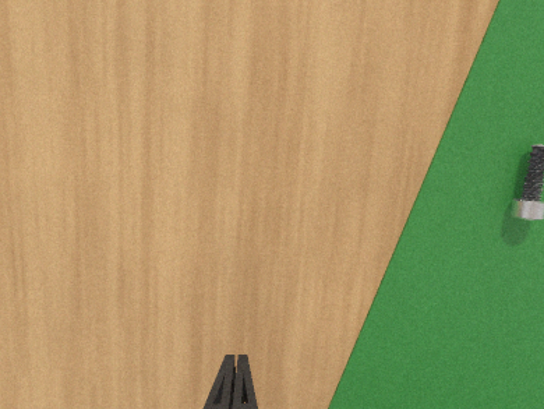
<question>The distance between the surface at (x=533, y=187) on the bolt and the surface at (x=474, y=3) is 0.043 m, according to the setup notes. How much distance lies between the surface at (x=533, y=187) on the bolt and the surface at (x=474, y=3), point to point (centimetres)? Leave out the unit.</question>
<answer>4.3</answer>
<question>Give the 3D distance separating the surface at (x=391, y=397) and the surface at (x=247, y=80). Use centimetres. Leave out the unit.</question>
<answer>8.9</answer>
